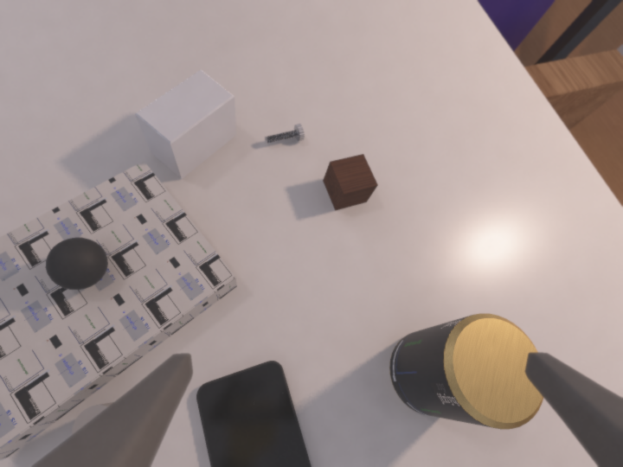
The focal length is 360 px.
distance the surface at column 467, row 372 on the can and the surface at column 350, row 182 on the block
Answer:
0.201 m
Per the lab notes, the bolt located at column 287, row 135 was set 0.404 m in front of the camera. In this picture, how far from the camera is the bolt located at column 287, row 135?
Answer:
0.404 m
